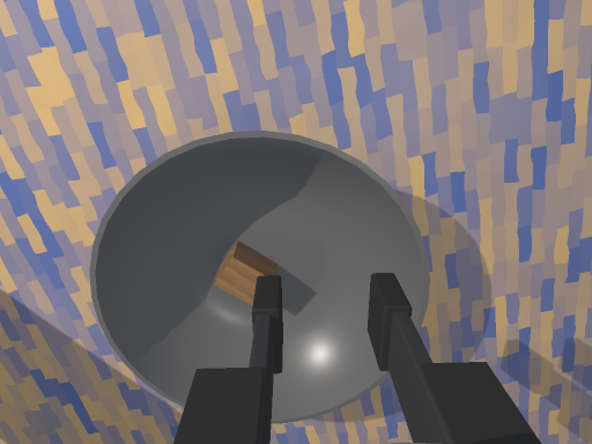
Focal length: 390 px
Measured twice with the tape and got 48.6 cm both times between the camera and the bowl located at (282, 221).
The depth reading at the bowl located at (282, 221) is 48.6 cm.
